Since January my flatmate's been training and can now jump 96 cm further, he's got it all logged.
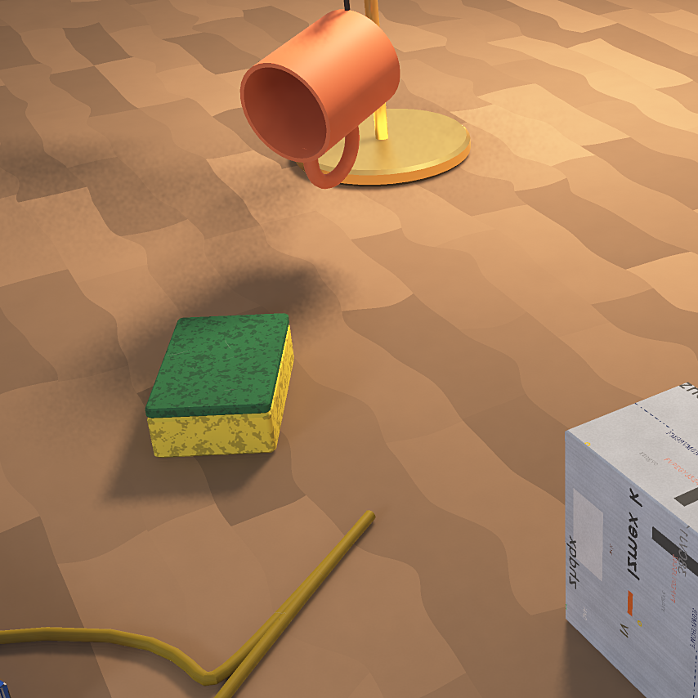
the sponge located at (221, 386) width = 8 cm
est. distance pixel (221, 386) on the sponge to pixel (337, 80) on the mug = 22 cm
